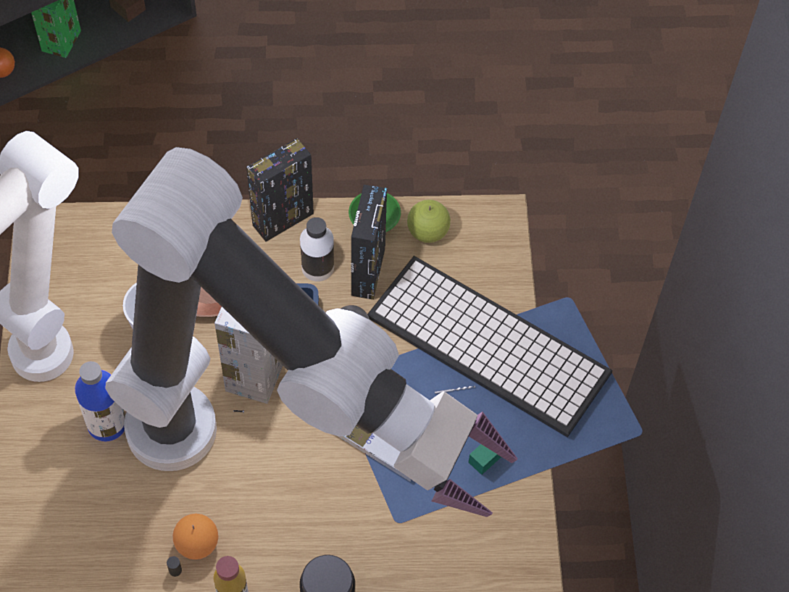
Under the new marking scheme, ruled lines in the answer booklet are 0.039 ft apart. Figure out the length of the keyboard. 1.2 ft
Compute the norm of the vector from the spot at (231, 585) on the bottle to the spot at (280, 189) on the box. 2.1 ft
